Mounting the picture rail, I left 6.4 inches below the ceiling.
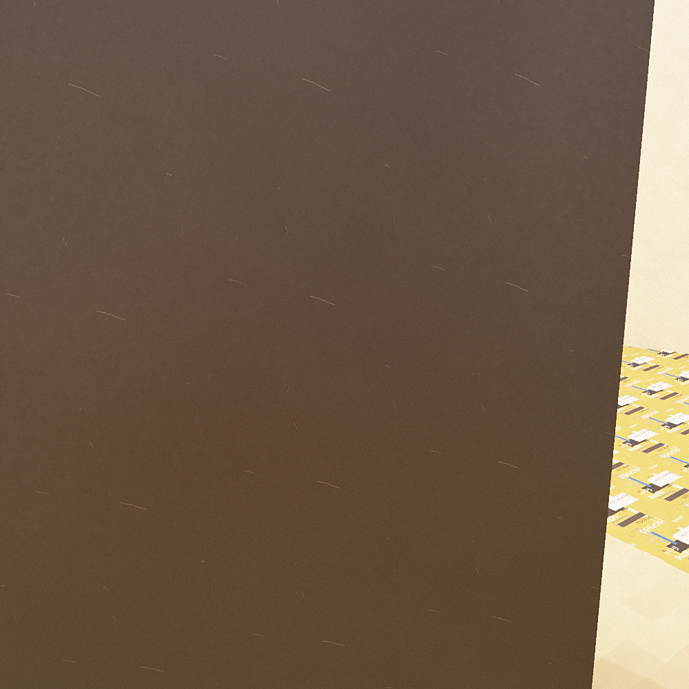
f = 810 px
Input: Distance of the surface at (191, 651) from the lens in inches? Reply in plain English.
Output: 13.5 inches from the camera.
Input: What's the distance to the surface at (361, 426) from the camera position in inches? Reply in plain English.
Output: It's 12.8 inches away.
